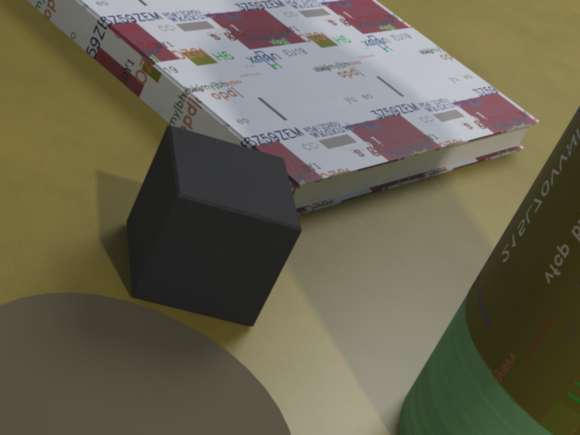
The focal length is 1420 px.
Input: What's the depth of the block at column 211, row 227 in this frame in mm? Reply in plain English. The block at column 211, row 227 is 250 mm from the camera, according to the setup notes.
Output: That's given as 250 mm.
